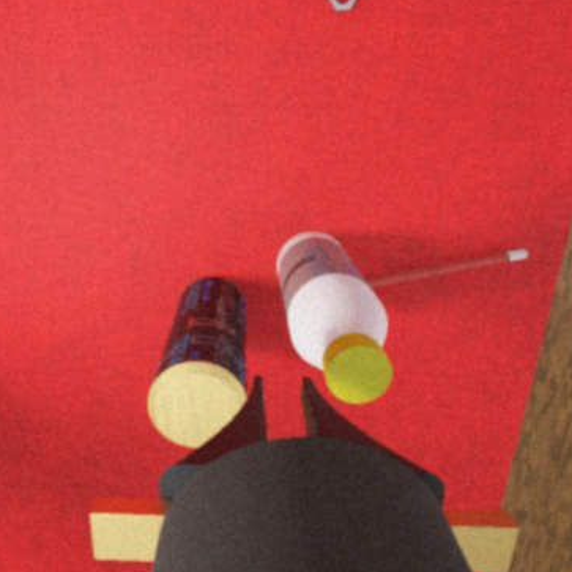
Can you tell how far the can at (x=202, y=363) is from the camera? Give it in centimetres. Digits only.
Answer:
23.9
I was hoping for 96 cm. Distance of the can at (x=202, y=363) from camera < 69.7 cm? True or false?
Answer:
true
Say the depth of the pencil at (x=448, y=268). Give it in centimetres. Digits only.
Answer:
36.7
